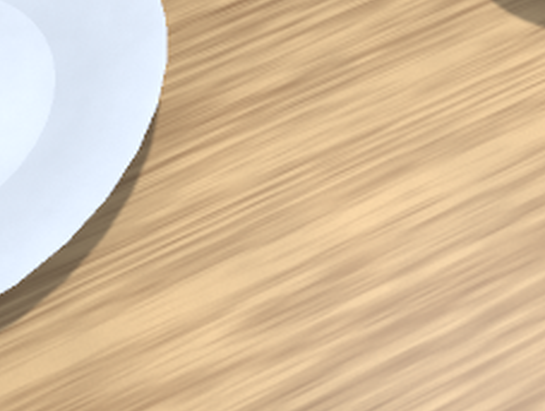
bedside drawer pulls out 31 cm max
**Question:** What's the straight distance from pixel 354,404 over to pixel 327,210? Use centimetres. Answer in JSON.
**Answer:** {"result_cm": 6}

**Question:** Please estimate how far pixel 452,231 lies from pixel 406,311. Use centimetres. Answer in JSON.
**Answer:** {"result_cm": 3}

